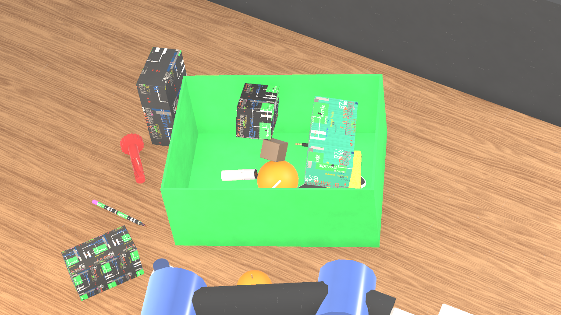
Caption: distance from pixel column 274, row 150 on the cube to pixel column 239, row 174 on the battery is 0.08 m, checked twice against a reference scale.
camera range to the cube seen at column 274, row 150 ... 2.53 m.
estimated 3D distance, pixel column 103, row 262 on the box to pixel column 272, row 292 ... 0.62 m.
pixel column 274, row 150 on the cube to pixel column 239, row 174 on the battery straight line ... 0.08 m.
